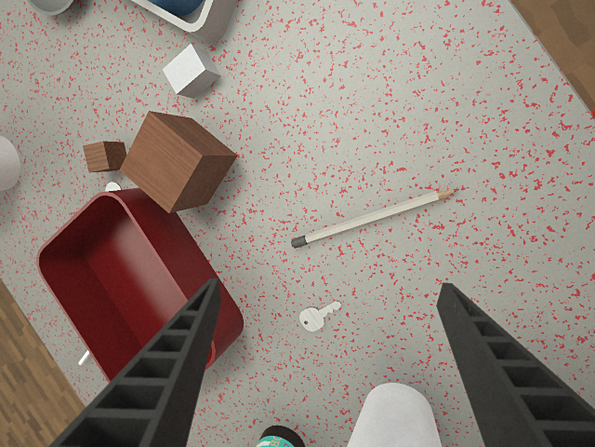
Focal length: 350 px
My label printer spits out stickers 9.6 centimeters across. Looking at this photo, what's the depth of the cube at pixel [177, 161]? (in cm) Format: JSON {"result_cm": 27.9}
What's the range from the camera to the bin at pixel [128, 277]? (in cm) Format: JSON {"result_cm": 38.9}
